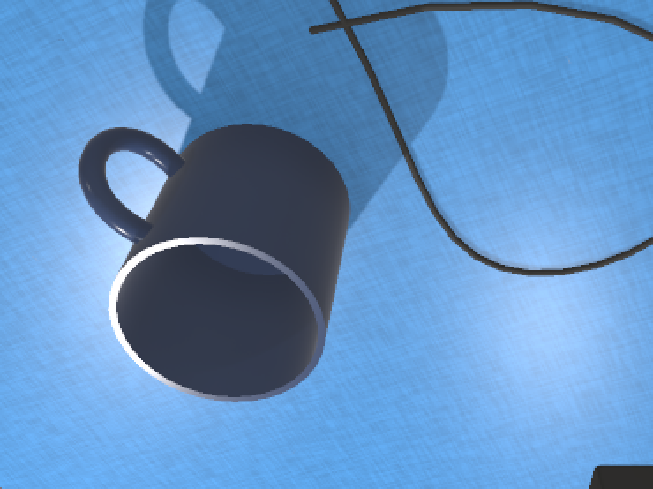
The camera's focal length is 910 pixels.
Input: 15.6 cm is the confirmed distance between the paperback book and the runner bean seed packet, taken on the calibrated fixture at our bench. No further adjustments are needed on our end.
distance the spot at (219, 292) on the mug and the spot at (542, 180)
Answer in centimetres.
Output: About 15.8 cm
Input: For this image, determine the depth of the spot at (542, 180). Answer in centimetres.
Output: About 39.9 cm
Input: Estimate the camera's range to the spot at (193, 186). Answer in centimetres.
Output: About 36.8 cm
